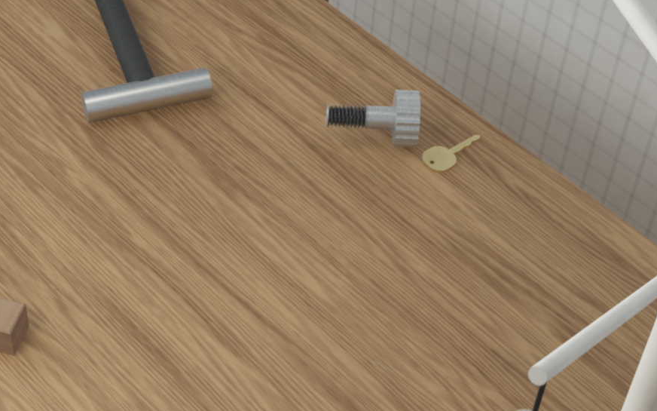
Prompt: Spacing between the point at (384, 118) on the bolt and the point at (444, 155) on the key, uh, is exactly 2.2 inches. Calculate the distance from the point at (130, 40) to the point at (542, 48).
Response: The direct distance between the point at (130, 40) and the point at (542, 48) works out to 18.6 inches.

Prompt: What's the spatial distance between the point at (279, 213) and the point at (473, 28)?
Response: Measured in 3D, the distance from the point at (279, 213) to the point at (473, 28) is 20.2 inches.

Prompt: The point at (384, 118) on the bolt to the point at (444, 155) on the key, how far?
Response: The point at (384, 118) on the bolt and the point at (444, 155) on the key are 2.2 inches apart.

